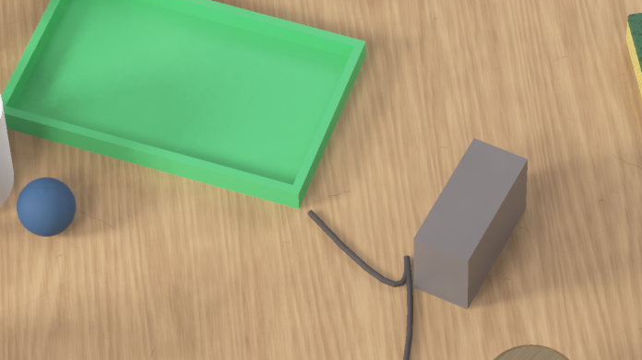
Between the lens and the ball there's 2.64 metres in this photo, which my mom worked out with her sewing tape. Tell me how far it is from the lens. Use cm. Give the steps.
Distance from the camera = 264.0 cm (from the question)
There's nothing to calculate: the depth is 264.0 cm.
